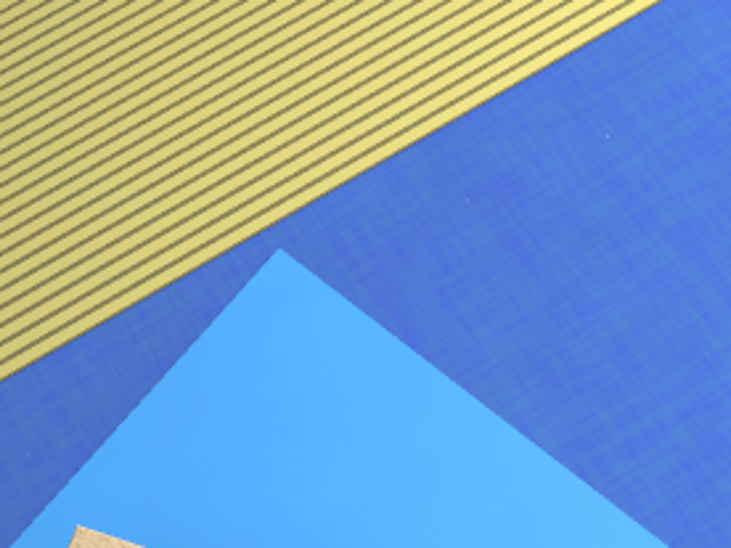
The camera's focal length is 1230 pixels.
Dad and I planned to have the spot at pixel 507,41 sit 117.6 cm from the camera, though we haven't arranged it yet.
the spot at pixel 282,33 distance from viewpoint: 144 cm
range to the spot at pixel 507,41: 140.1 cm
